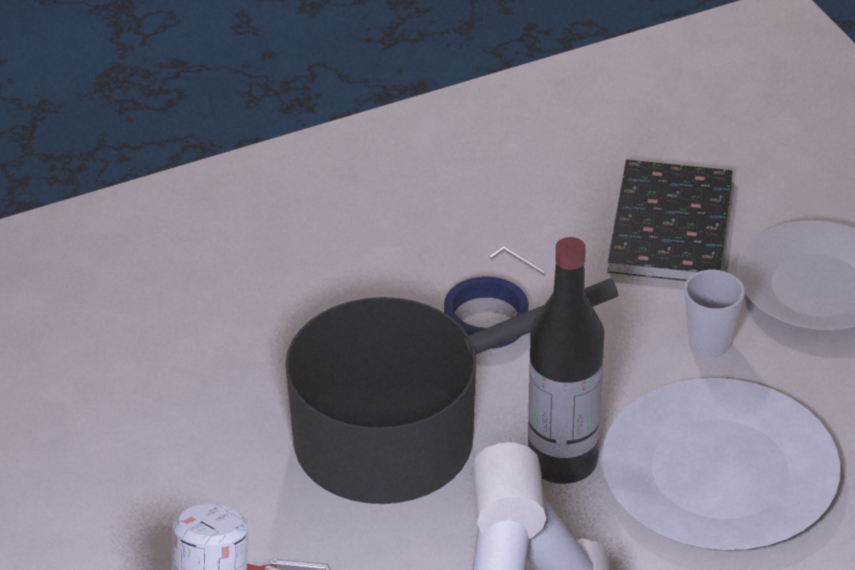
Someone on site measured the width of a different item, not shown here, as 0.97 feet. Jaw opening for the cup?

0.2 feet.

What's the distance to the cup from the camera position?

8.9 feet.

